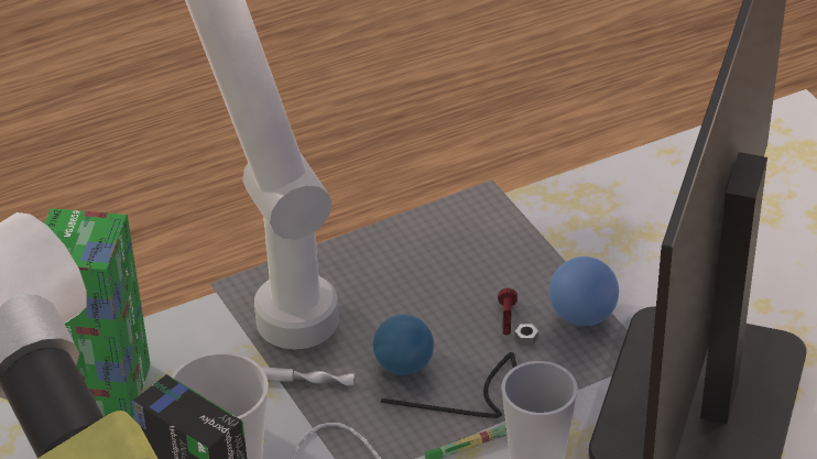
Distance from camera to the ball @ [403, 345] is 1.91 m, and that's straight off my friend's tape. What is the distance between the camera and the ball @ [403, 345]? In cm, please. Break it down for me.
Distance = 191.0 cm (as stated)
Answer: 191.0 cm
